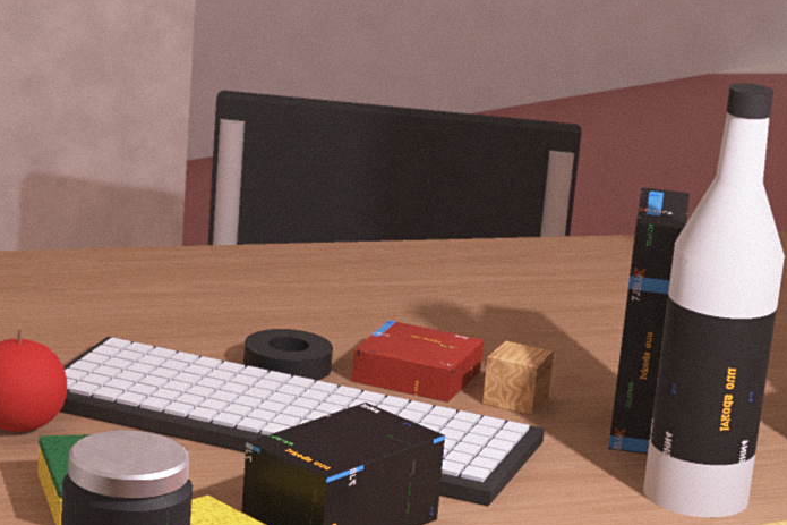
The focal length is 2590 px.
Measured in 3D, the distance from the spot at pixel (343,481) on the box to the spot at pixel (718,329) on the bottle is 0.29 meters.
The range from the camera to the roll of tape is 2 meters.
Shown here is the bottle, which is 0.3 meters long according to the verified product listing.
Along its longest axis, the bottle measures 0.3 meters.
